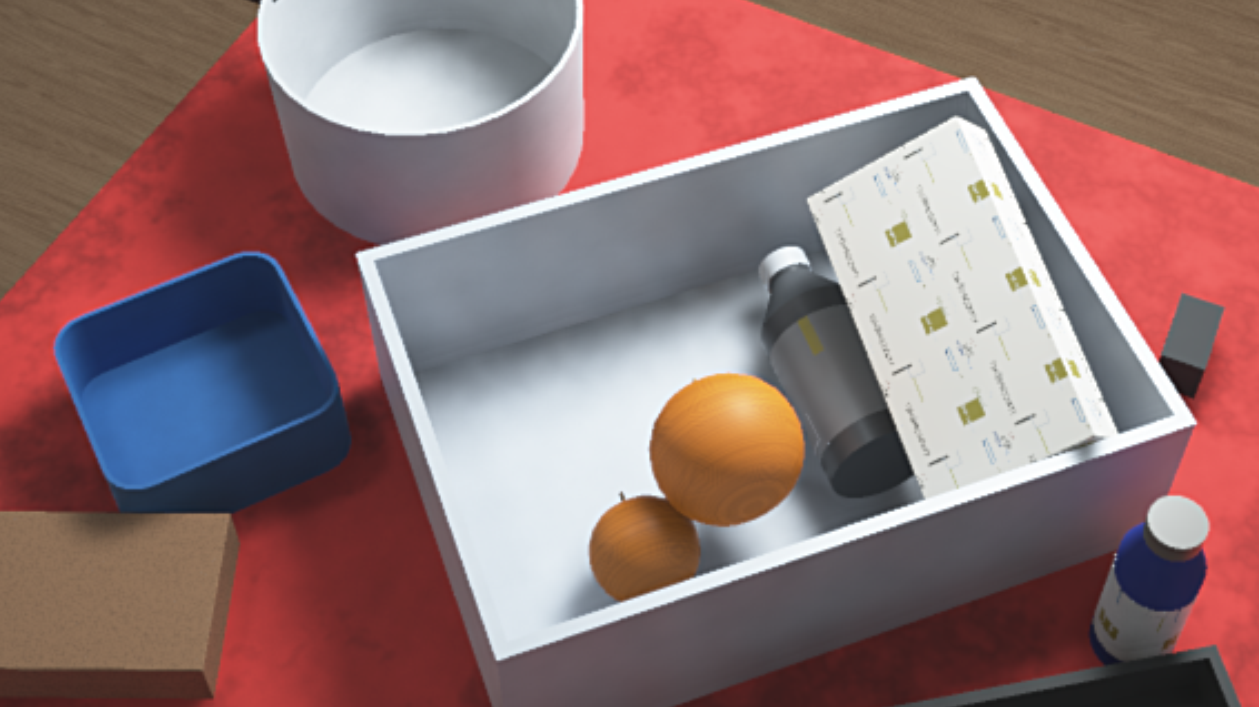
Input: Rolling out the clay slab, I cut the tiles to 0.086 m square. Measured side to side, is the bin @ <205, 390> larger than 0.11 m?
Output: yep
